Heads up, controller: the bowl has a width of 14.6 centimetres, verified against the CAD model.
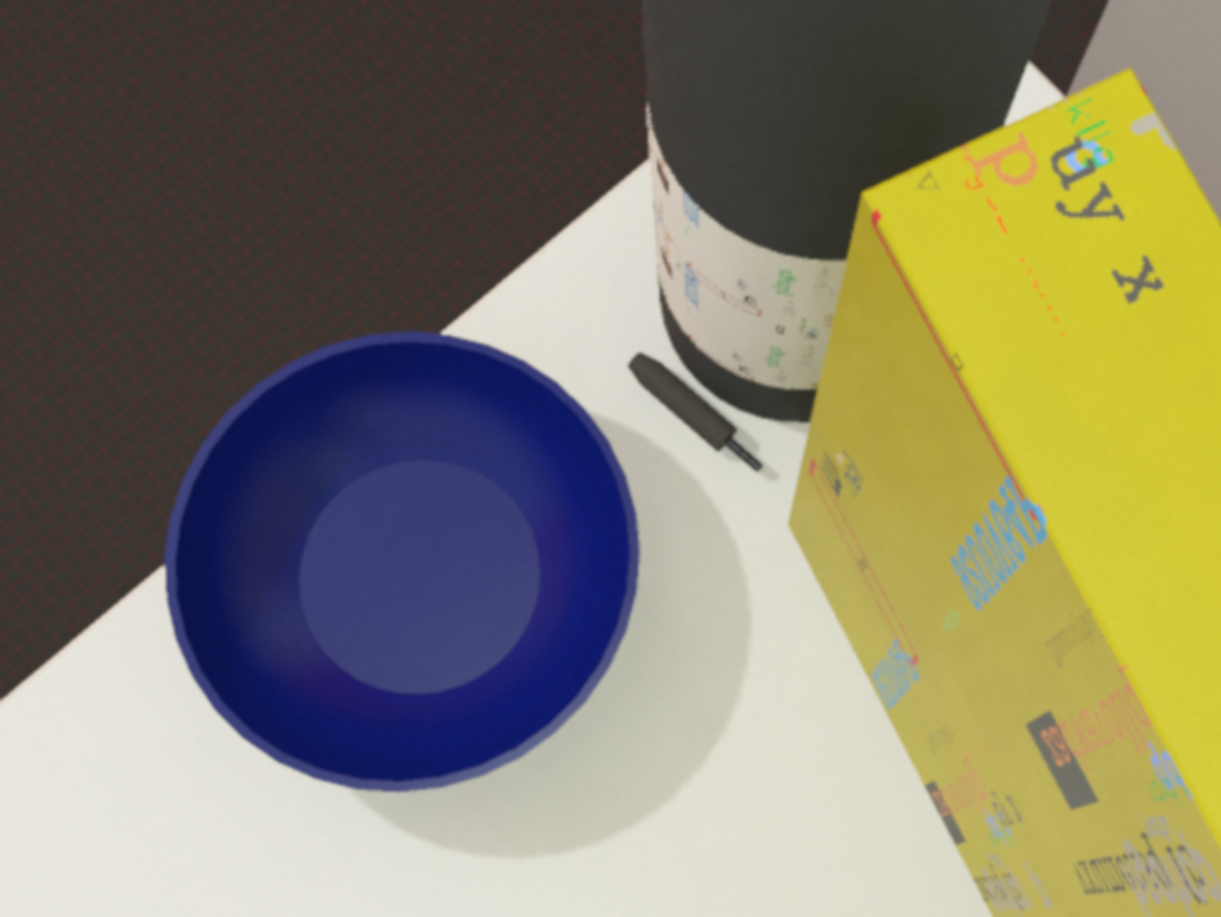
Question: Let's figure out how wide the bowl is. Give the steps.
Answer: Physical size = 14.6 cm (from the question)
So the width is 14.6 cm.
